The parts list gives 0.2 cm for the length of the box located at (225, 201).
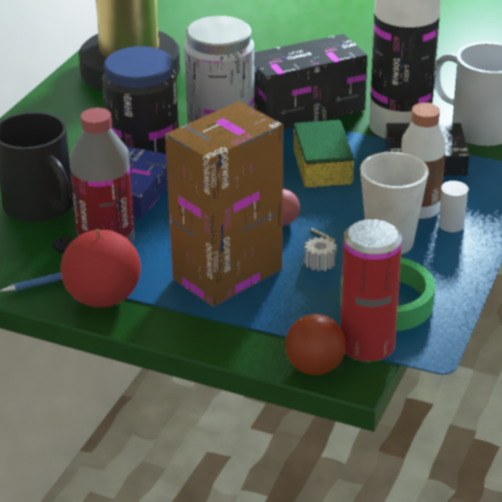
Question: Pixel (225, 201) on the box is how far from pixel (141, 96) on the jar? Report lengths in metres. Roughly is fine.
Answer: 0.3 metres

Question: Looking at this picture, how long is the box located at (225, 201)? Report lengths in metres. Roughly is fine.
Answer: I think there's been a mix-up: it looks like 0.2 metres, not 0.2 cm.

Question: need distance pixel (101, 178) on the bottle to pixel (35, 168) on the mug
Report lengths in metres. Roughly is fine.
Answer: 0.1 metres

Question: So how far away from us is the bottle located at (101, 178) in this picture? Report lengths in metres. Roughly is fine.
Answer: 1.4 metres

